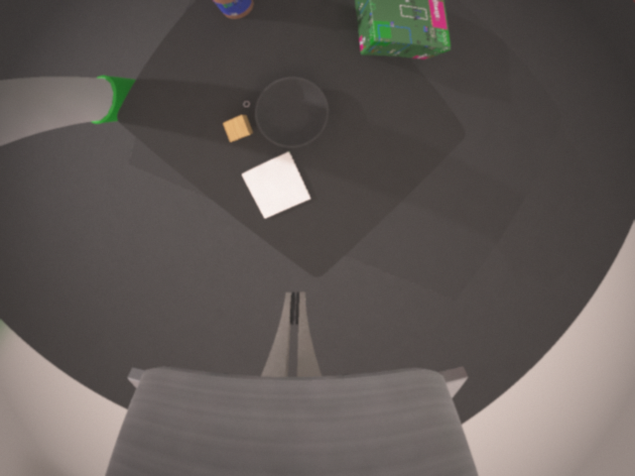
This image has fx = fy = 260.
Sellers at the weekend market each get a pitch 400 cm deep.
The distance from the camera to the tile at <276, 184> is 39.8 cm.
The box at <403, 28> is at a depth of 23.6 cm.
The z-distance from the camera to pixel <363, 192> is 41.9 cm.
